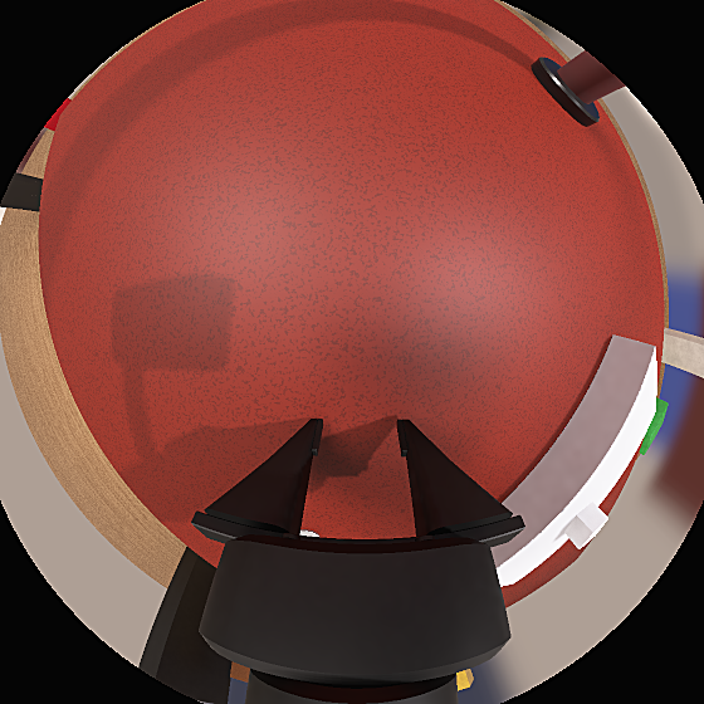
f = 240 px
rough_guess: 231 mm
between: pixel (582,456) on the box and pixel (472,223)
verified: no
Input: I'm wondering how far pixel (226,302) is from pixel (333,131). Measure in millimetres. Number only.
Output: 101
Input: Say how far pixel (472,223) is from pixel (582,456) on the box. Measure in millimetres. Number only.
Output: 183
